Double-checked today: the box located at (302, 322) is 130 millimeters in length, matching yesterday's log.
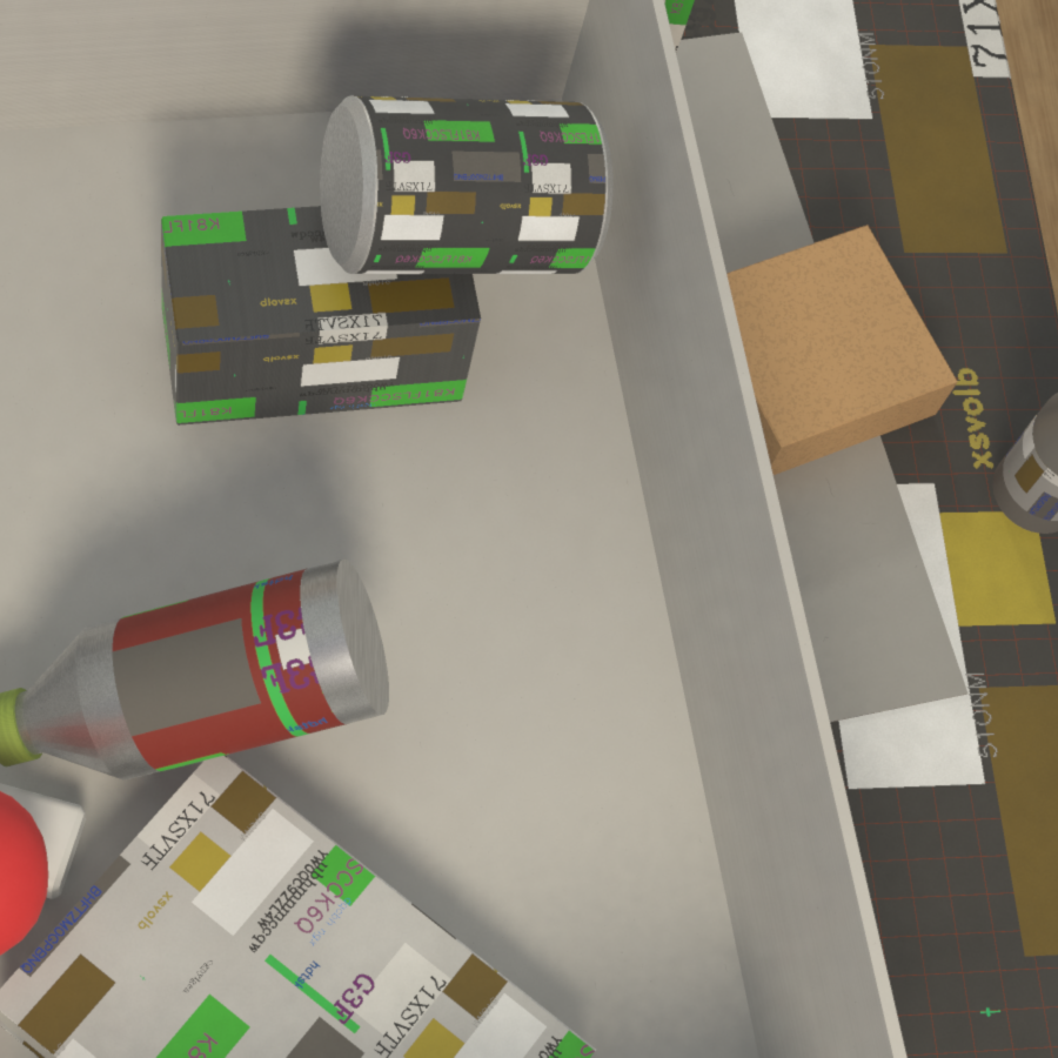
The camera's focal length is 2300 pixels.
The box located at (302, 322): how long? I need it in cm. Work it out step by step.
Physical span ≈ 13.0 cm, as given
There's nothing to calculate: the length is 13.0 cm.
